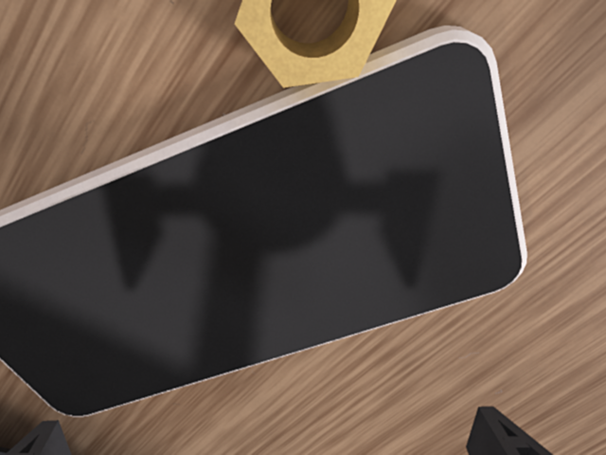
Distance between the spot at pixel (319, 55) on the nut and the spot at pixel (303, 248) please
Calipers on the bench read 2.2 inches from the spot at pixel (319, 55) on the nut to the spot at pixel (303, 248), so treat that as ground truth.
2.2 inches

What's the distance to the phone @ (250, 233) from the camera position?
5.3 inches

